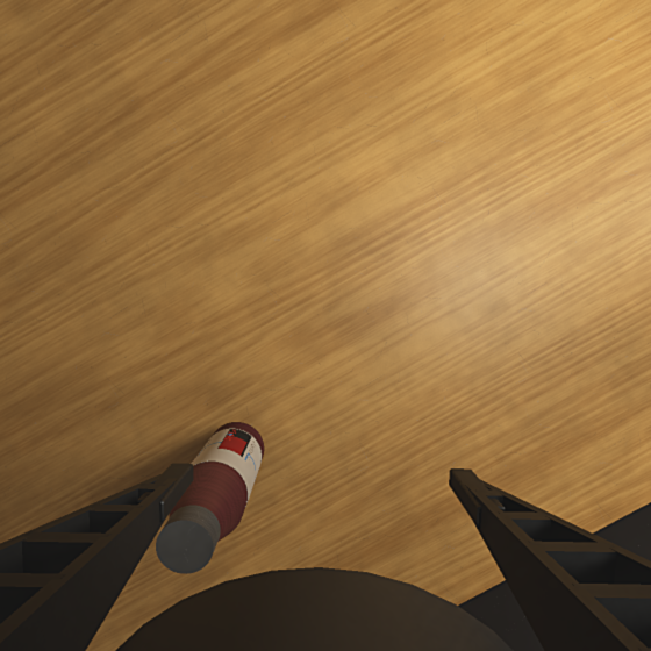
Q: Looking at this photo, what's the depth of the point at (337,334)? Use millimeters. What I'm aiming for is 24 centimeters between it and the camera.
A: 291
